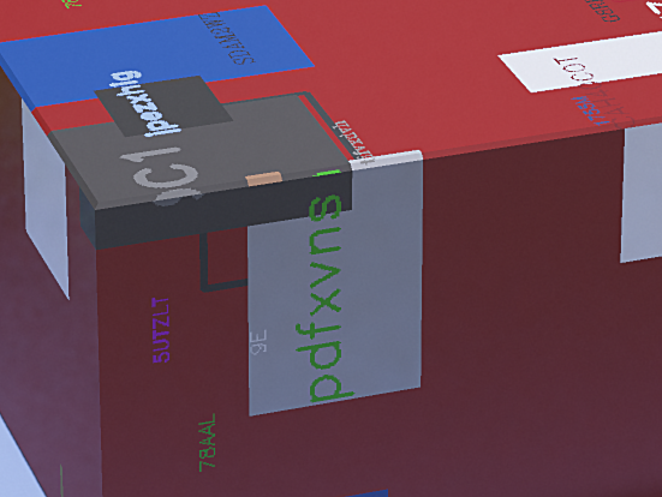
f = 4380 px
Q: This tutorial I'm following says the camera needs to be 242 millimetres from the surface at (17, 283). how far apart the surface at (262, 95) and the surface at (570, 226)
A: It's about 53 millimetres.
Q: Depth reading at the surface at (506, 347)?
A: Approximately 698 millimetres.
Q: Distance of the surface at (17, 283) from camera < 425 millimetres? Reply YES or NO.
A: NO.
